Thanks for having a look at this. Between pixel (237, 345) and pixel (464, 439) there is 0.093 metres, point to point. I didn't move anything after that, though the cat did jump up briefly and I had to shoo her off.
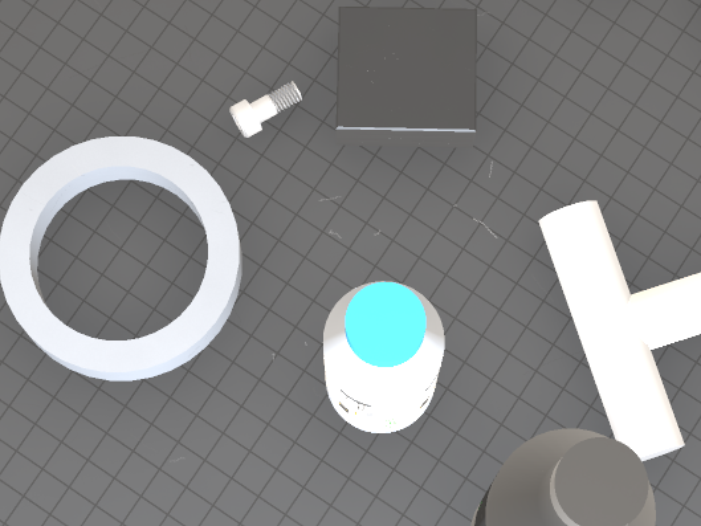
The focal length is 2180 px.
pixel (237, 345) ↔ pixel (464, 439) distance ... 0.093 metres
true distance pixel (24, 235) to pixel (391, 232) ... 0.14 metres
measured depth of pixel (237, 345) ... 0.833 metres
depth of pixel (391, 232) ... 0.842 metres
